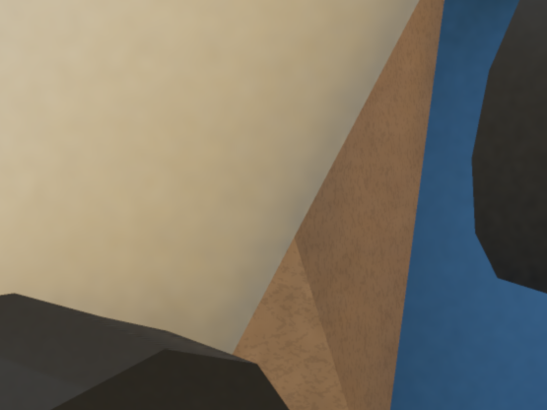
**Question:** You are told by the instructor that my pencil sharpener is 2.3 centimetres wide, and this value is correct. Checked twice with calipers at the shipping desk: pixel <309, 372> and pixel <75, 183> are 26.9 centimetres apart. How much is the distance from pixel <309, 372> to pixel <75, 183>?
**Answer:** 26.9 centimetres

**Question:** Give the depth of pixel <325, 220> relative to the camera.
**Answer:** roughly 47.8 centimetres

